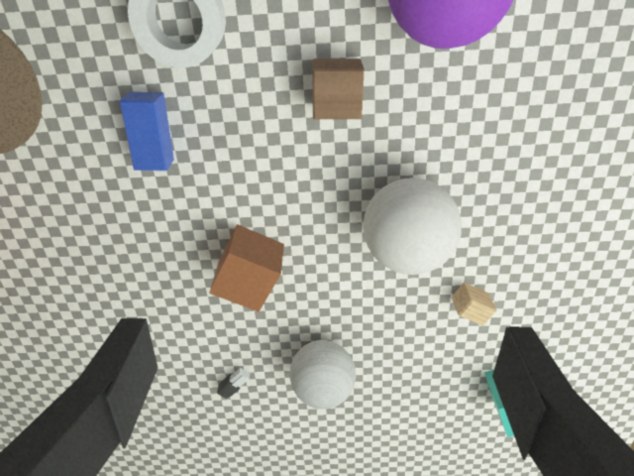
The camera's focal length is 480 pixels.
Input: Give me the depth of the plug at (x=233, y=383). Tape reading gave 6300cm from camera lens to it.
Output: I think there's been a mix-up: it looks like 44.4cm, not 6300cm.
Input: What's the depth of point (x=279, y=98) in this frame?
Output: 31.7cm
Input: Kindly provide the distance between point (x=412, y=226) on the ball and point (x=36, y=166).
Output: 26.5cm
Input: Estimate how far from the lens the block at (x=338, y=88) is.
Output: 28.4cm
